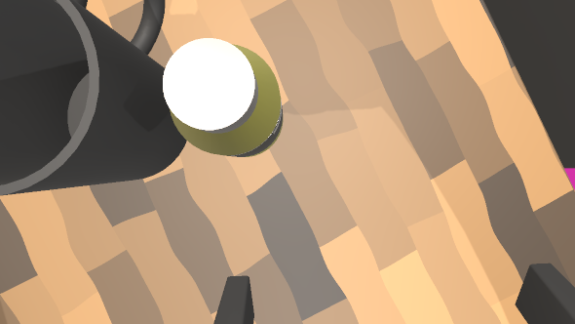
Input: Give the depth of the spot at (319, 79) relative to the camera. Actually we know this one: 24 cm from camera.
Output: 24 cm
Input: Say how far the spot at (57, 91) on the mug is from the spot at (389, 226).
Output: ~22.7 cm
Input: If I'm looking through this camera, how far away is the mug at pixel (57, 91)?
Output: ~22.2 cm
